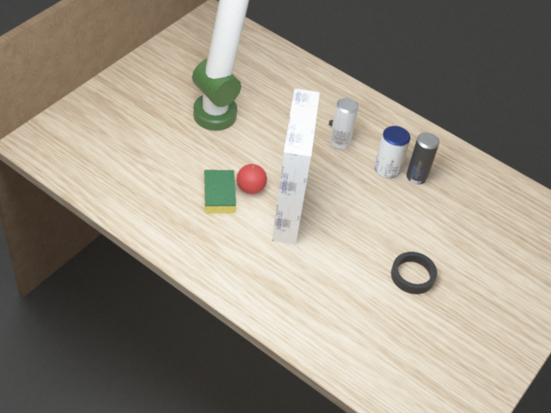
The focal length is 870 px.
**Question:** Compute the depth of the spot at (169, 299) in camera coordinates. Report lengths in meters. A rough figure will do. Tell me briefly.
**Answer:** Maybe 2.6 m.

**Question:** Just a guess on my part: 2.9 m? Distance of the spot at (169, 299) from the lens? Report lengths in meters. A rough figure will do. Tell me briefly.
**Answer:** That's 2.6 m.

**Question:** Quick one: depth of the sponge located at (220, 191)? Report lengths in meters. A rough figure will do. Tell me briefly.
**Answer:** About 2 m.

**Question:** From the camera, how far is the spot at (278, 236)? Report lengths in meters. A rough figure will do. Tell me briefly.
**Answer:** Looks like 1.9 m.

